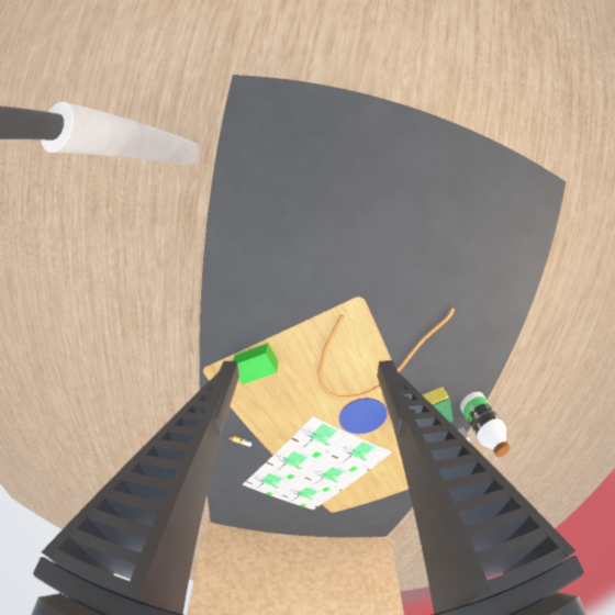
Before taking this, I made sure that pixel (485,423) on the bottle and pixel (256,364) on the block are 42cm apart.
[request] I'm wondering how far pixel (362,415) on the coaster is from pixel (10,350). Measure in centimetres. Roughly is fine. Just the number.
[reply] 219
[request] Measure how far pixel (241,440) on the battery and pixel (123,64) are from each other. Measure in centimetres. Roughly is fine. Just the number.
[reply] 138
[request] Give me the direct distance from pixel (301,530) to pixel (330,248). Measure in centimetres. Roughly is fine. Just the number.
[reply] 83
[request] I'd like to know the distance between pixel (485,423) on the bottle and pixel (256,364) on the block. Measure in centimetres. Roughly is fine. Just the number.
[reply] 42
